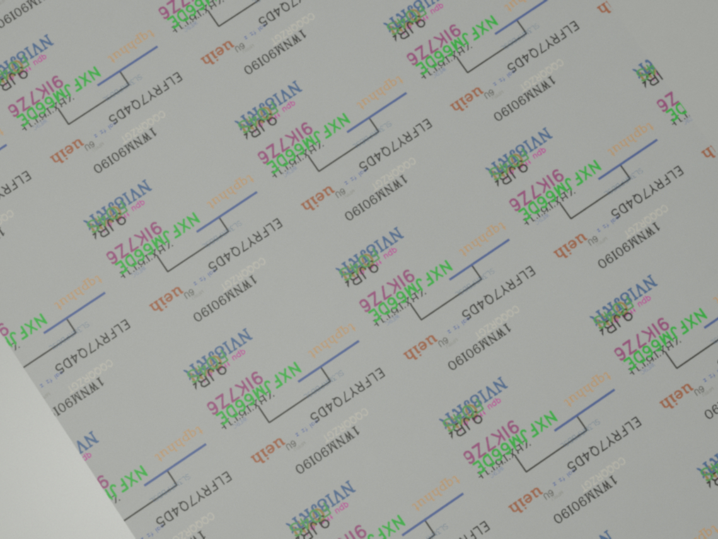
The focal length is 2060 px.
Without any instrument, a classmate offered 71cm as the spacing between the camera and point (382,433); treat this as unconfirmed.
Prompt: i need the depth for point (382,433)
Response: Maybe 61.2cm.

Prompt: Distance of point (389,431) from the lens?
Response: Around 61.2cm.

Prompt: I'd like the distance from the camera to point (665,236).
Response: Looks like 62.2cm.

